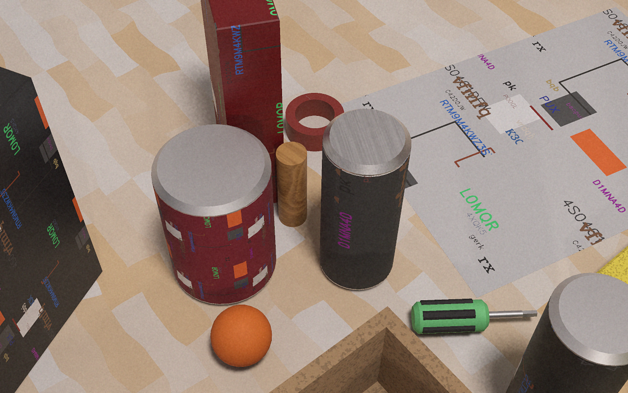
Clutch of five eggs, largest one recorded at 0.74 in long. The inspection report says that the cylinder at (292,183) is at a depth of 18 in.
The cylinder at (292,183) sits 18 in from the camera.
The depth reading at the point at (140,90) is 22.2 in.
